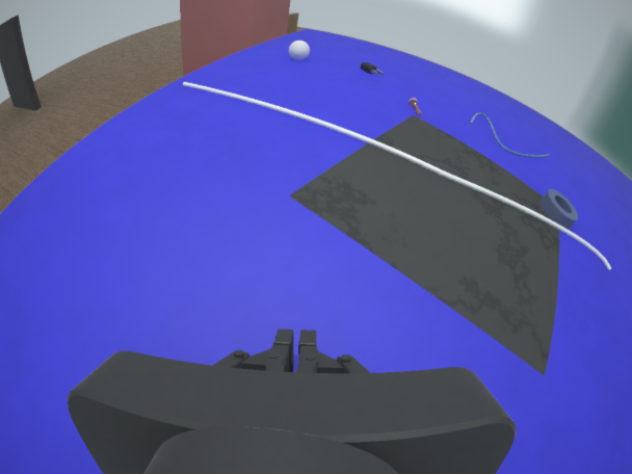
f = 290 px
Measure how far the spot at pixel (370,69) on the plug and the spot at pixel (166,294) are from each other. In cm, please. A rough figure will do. Approximately 51 cm
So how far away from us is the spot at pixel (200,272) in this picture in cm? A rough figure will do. Approximately 18 cm
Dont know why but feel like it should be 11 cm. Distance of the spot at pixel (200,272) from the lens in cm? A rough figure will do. Approximately 18 cm
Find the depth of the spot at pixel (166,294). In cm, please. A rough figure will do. Approximately 16 cm
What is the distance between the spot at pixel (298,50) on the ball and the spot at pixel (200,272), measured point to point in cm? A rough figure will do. Approximately 46 cm
